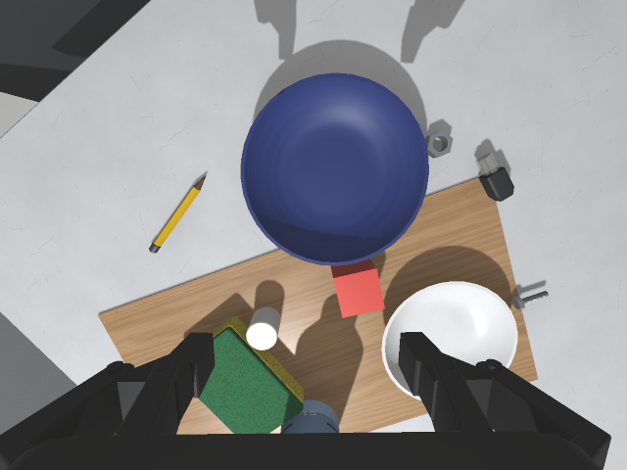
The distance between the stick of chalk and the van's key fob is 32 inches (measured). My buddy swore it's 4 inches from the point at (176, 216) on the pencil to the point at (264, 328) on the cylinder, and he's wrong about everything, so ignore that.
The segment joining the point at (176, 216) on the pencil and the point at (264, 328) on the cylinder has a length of 5 inches.
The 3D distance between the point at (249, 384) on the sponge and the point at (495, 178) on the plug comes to 11 inches.
